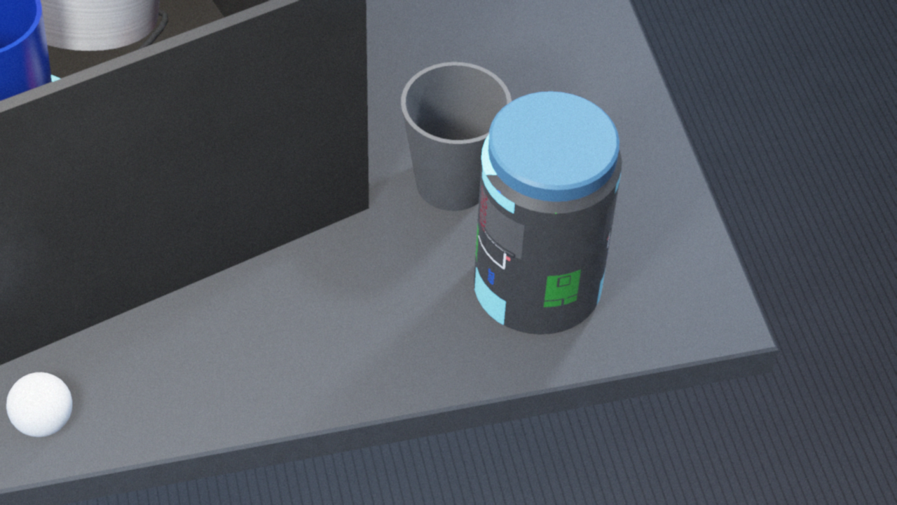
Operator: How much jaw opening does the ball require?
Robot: 1.5 inches
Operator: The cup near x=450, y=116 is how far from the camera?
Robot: 47.5 inches
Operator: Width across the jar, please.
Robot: 3.3 inches
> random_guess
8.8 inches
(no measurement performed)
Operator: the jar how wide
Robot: 3.3 inches
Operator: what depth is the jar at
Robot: 40.8 inches
